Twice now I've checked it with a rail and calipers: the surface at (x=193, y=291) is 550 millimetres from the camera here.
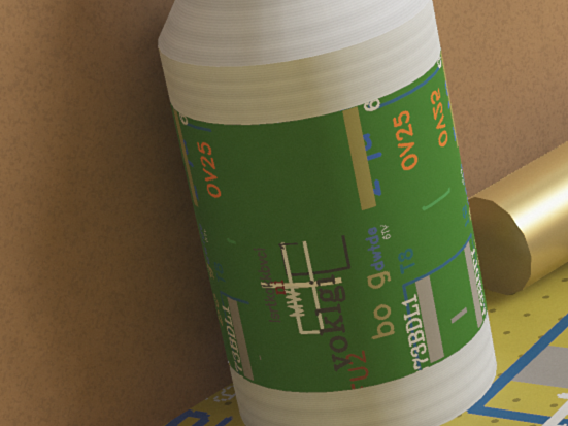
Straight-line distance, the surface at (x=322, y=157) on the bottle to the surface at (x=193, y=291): 72 millimetres.
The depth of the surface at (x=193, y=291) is 550 millimetres.
